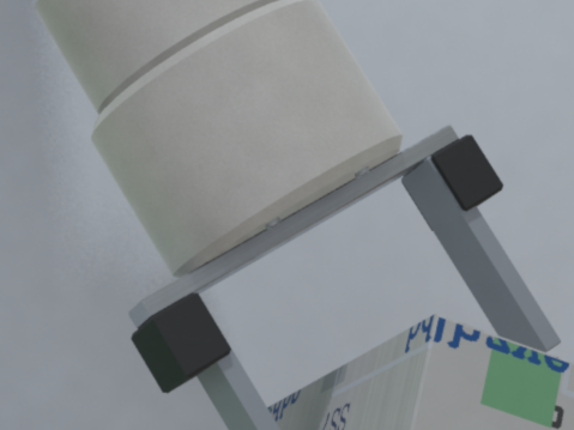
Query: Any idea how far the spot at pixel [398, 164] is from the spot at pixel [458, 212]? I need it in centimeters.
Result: around 2.4 cm
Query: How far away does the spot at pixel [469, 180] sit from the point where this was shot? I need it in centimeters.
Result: around 54.6 cm
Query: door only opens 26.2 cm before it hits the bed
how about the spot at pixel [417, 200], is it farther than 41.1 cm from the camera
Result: yes
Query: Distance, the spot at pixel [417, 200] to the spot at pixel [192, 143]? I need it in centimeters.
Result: around 9.5 cm
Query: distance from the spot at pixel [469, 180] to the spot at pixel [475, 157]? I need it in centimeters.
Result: around 0.8 cm
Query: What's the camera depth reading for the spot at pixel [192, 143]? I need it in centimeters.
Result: around 50.2 cm
